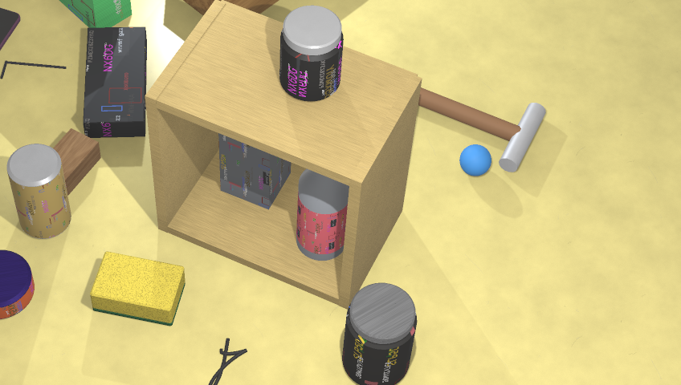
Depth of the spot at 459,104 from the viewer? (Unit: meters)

Its depth is about 1.91 metres.

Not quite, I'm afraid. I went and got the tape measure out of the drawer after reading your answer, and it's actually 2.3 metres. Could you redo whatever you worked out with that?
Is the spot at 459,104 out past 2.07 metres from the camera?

Yep

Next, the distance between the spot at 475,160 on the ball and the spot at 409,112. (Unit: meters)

I get 0.3 metres.

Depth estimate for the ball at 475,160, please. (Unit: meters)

The camera is 2.21 metres from the ball at 475,160.

